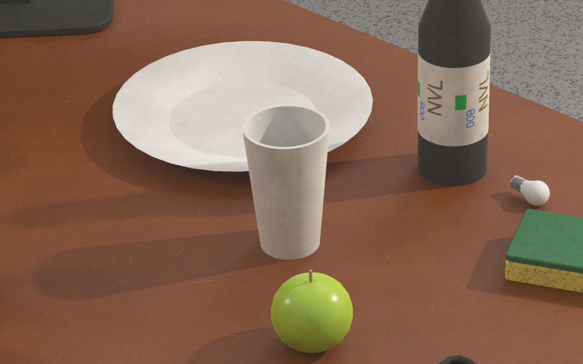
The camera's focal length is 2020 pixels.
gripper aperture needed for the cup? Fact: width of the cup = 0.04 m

0.04 m

